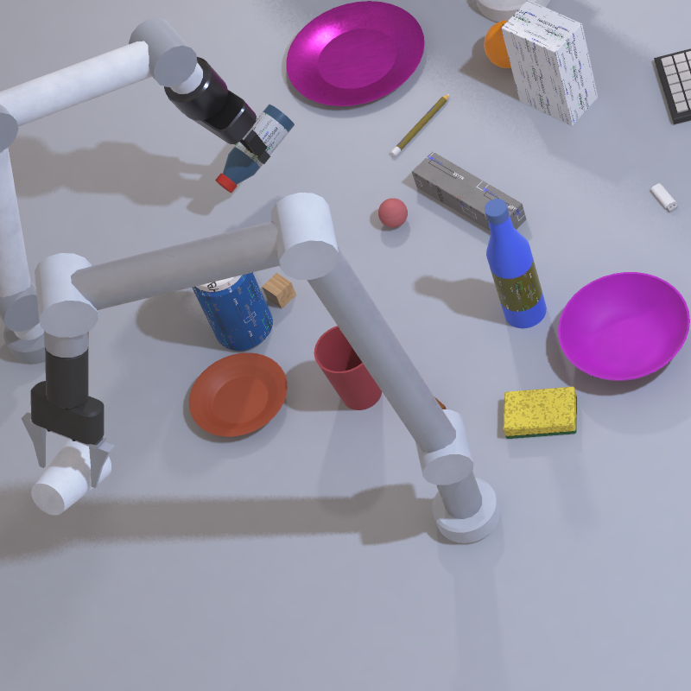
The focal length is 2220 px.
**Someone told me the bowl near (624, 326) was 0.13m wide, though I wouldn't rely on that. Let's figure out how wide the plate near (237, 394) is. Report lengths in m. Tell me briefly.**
Around 0.14m across.

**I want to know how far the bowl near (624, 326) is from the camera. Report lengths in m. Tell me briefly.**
Maybe 3.05m.

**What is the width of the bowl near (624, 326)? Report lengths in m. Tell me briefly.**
Just about 0.18m.

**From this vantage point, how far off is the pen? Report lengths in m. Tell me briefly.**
Maybe 3.32m.

